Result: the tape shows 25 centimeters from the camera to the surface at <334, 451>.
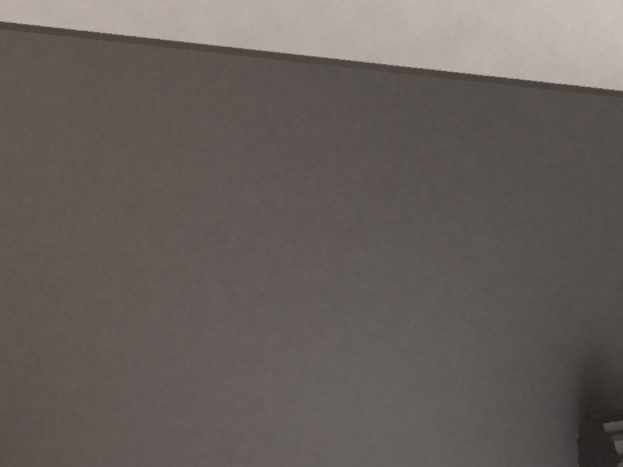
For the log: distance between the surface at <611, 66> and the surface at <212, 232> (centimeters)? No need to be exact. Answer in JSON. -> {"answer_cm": 80}
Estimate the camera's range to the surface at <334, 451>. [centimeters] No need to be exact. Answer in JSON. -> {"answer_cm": 25}
